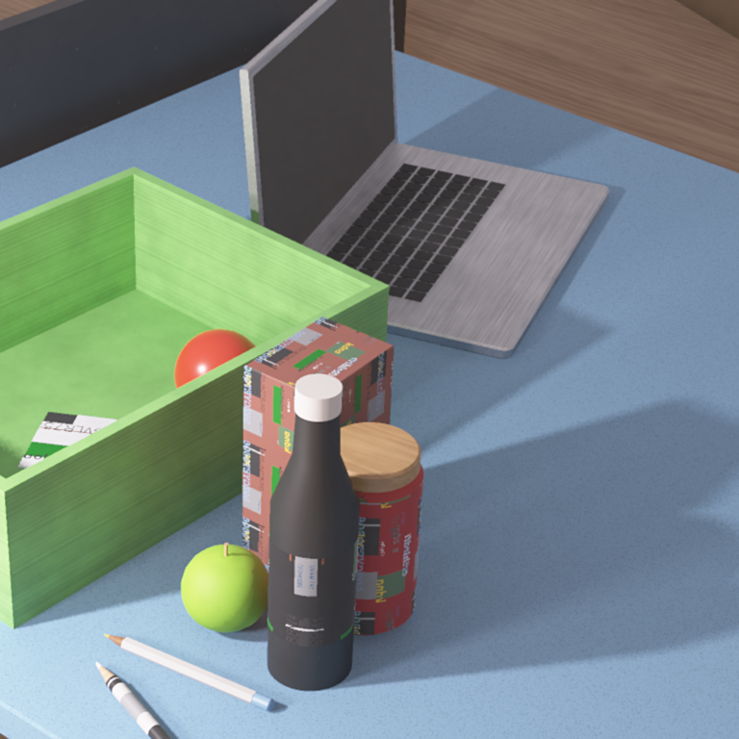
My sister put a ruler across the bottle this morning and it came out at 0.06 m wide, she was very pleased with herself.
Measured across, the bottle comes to 0.06 m.
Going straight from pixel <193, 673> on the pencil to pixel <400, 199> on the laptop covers 0.75 m.
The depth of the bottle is 1.32 m.
